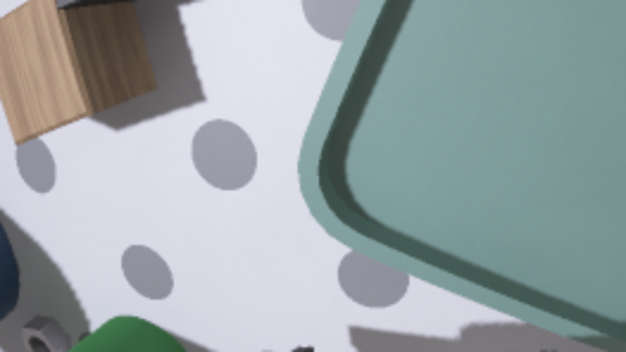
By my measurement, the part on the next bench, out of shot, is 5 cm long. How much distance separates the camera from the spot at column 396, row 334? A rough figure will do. 16 cm.
